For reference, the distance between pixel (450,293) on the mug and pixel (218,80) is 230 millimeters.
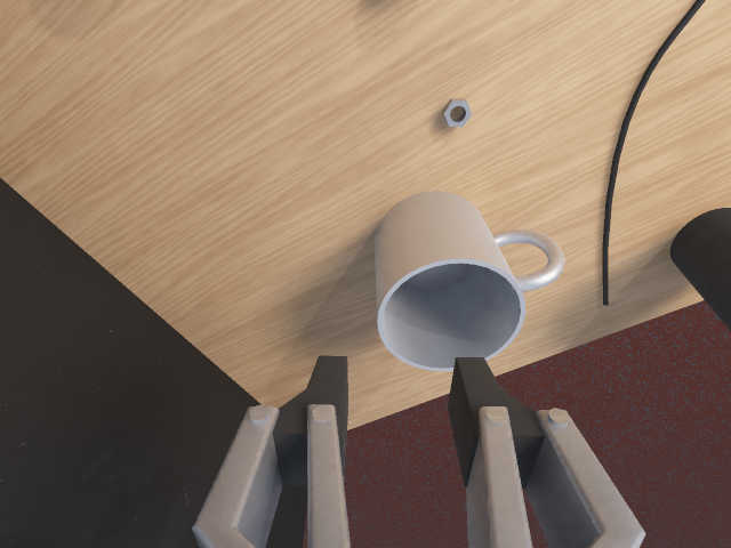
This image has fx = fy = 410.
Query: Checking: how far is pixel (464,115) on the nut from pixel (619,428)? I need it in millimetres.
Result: 2291
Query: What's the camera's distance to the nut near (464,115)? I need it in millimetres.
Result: 267
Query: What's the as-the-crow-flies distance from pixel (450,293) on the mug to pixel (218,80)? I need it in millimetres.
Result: 230
